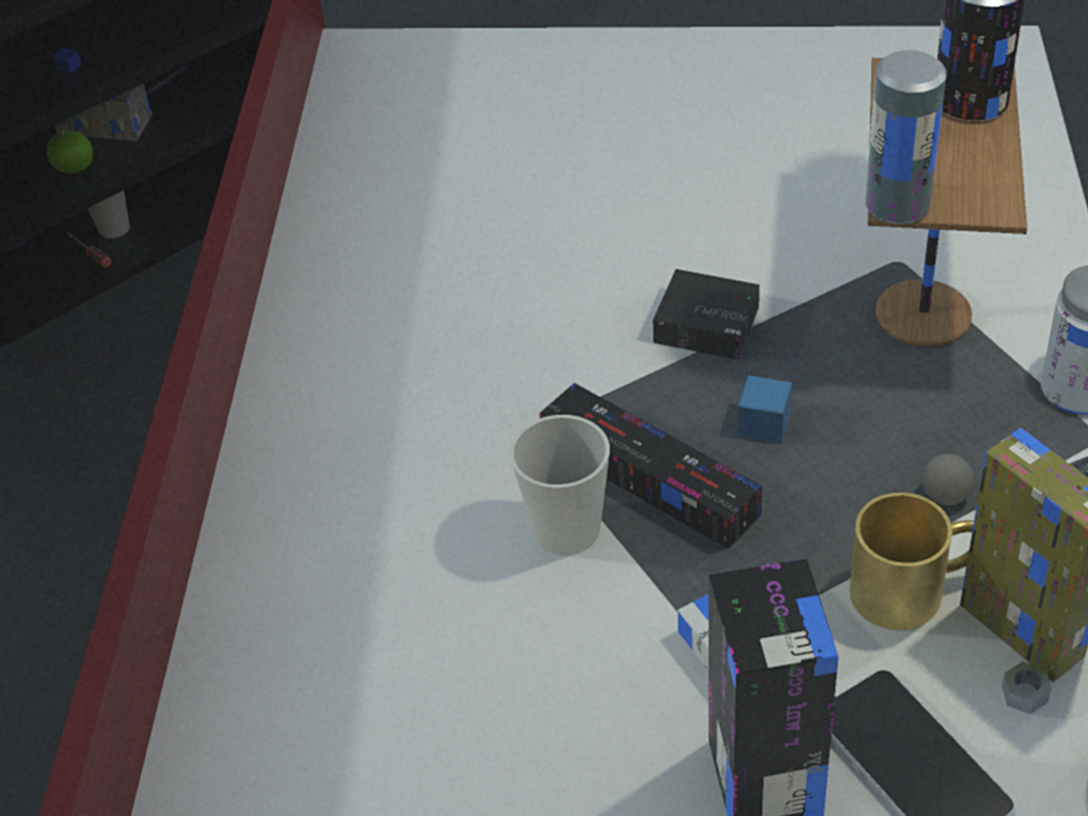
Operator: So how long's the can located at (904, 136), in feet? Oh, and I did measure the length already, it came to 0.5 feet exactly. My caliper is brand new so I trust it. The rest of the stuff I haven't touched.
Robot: 0.5 feet
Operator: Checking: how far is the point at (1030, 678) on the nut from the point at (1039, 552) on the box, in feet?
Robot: 0.4 feet
